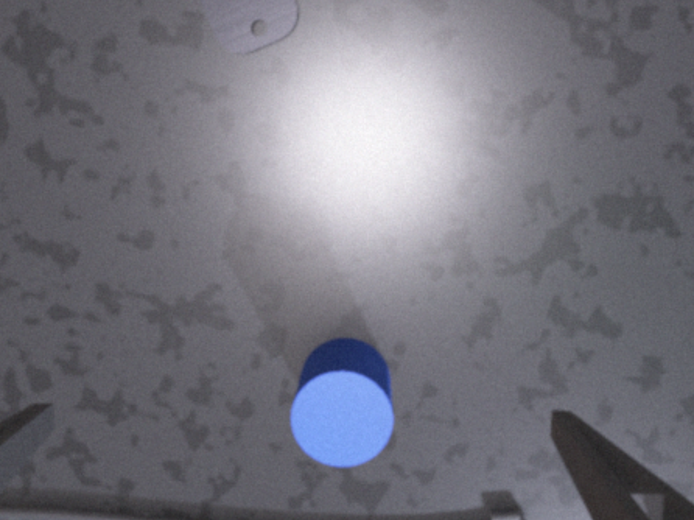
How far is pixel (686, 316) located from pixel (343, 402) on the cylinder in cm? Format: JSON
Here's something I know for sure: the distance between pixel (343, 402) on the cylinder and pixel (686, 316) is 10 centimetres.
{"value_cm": 10}
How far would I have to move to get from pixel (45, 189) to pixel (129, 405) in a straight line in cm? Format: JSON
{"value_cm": 6.7}
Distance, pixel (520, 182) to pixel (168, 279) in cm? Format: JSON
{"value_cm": 10.1}
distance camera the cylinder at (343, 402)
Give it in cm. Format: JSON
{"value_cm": 19}
